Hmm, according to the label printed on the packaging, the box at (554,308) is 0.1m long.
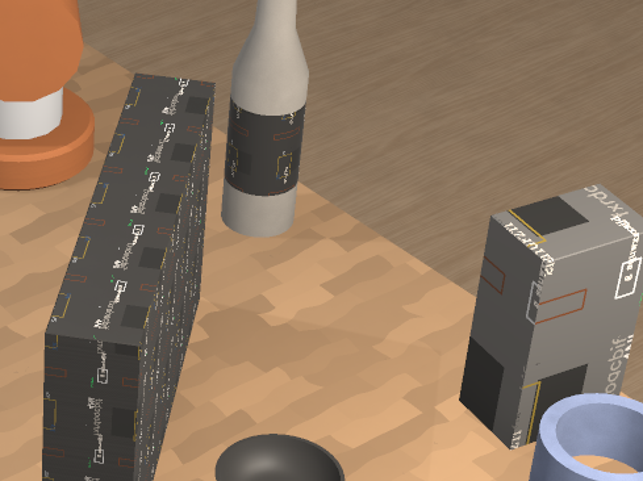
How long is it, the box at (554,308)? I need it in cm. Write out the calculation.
Physical size ≈ 10.0 cm (given)
Answer: 10.0 cm
